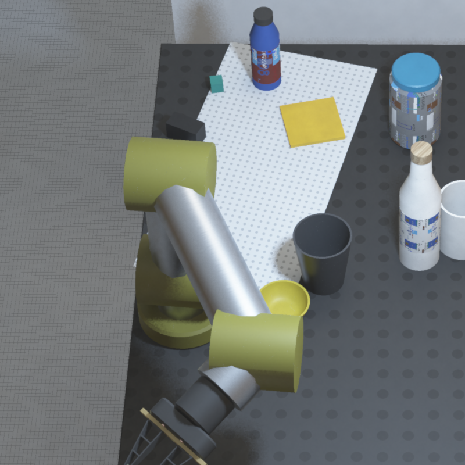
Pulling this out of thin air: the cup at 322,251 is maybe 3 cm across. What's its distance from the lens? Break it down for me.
Real span ≈ 7.6 cm
Edge pixels: (295, 248), (347, 258)
Span in pixels = √((347 − 295)² + (258 − 248)²) = 53 px
Focal length ≈ 2130 px
Depth = focal length × real span / span in pixels = 2130 × 7.6 / 53 = 305.4 cm
